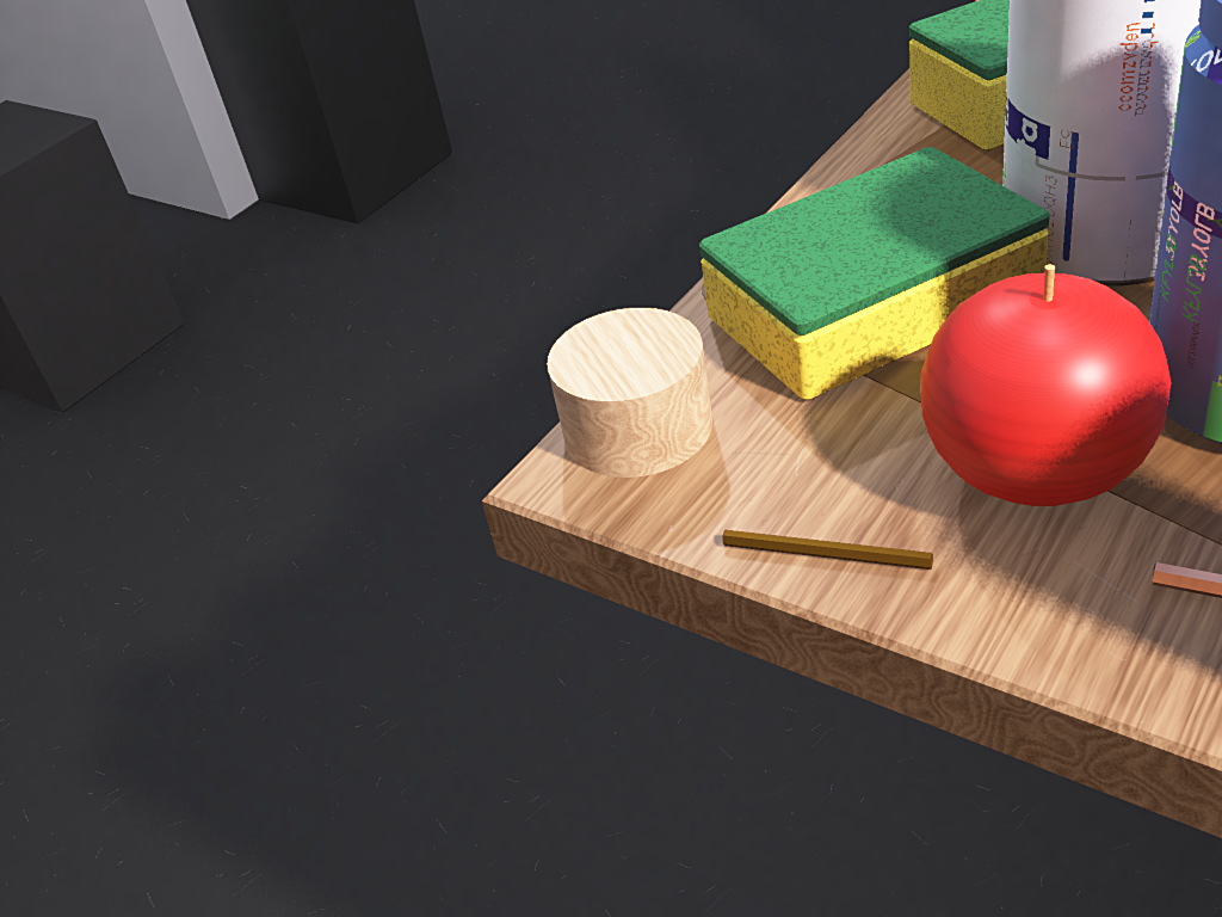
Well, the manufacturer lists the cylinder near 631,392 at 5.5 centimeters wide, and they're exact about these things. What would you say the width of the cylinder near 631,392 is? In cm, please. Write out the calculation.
True span = 5.5 cm, as given
Answer: 5.5 cm
